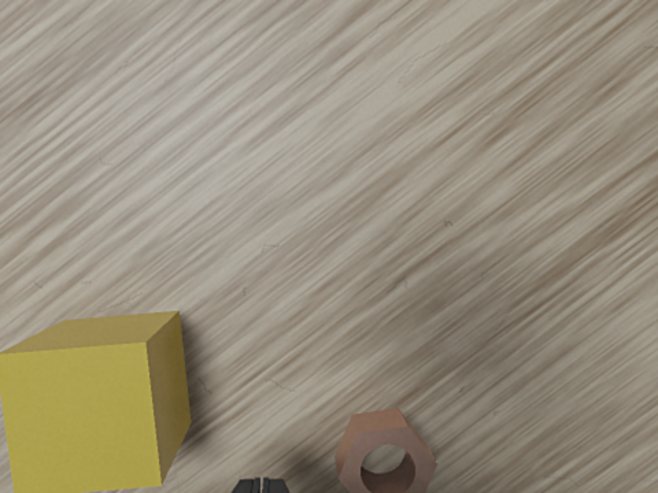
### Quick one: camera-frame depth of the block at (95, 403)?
0.12 m

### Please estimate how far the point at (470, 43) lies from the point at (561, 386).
0.111 m

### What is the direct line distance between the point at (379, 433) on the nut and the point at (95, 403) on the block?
0.079 m

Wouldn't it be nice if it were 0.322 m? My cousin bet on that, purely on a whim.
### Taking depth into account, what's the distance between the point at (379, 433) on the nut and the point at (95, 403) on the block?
0.079 m

